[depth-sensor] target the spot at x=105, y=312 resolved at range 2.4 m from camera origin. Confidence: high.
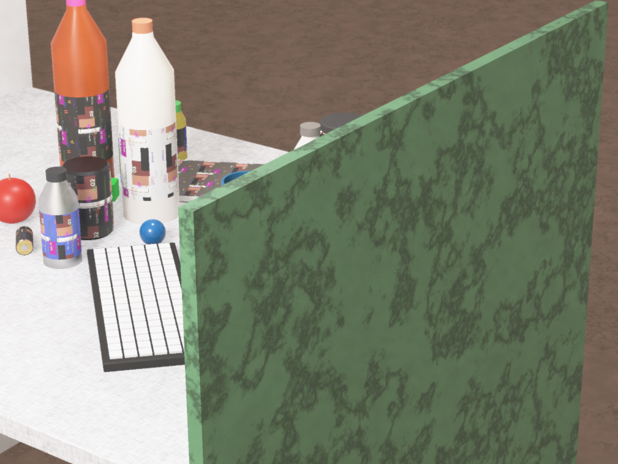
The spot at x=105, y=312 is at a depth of 2.4 m.
